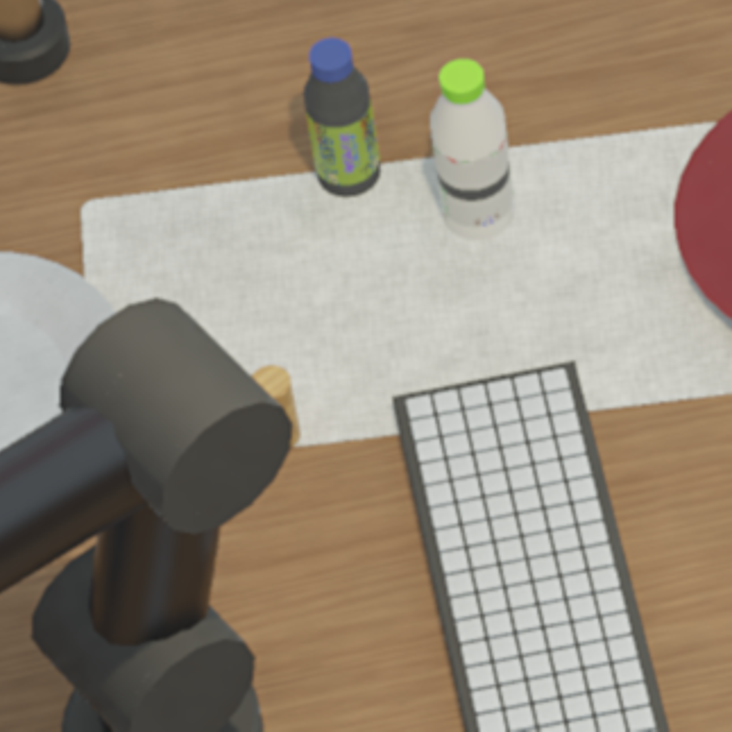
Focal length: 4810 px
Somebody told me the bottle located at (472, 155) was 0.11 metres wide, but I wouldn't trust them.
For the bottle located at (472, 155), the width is 0.05 metres.
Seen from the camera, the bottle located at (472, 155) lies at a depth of 3.36 metres.
